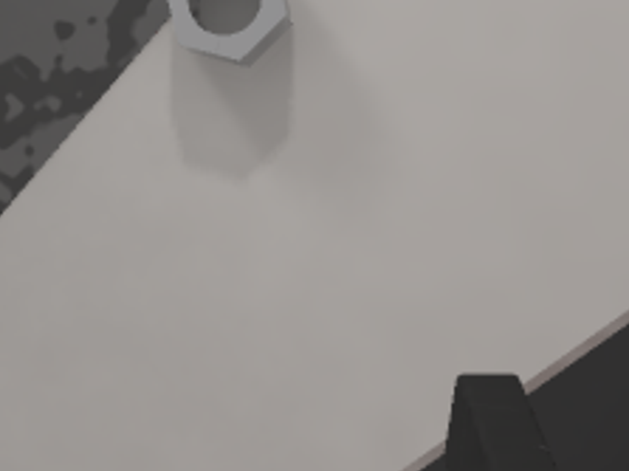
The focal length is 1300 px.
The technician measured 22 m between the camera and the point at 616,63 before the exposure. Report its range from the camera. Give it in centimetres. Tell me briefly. 22 m can't be right. It looks like about 22.4 cm.
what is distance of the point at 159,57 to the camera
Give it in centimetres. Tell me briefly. It's 23.1 cm away.
